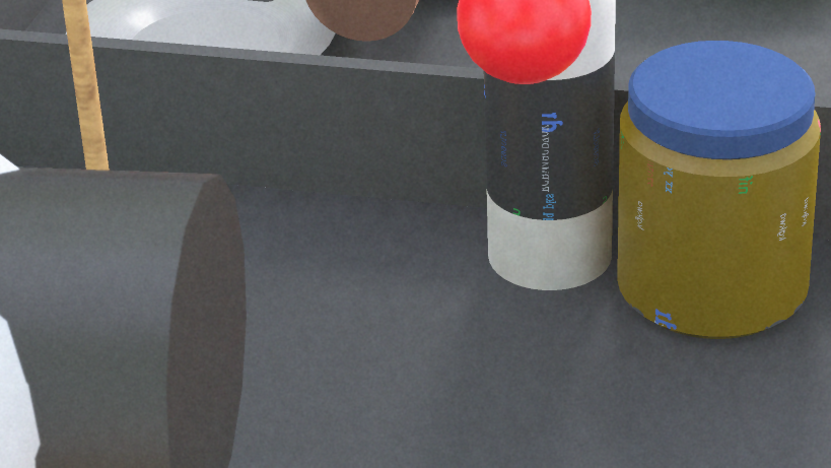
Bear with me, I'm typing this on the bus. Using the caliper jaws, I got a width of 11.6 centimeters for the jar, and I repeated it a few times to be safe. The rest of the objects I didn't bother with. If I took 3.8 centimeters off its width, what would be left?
7.8 centimeters
